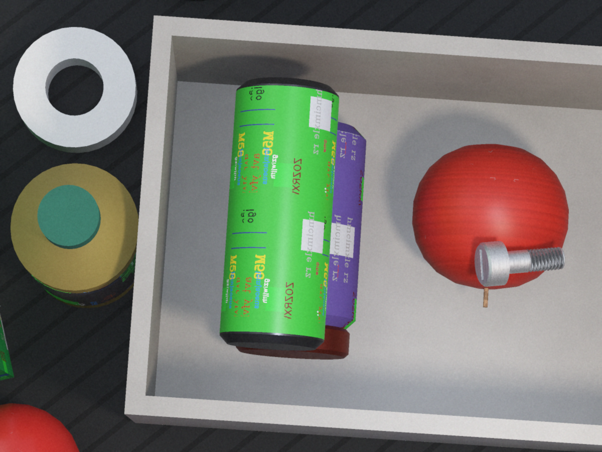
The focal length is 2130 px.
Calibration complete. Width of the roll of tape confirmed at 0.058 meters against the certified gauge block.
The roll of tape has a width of 0.058 meters.
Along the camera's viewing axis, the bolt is 0.941 meters out.
